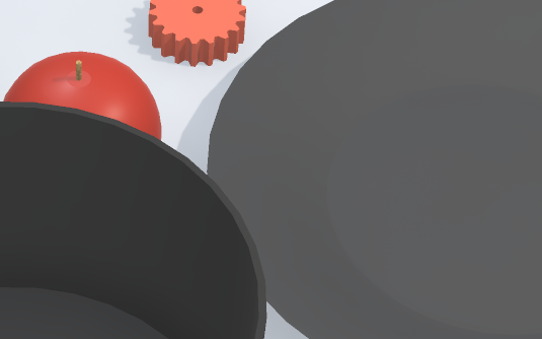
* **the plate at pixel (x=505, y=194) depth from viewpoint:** 37.9in
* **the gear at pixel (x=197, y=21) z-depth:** 39.9in
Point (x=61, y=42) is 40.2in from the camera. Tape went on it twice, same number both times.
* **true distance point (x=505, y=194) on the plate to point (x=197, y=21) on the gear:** 6.9in
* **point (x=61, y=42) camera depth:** 40.2in
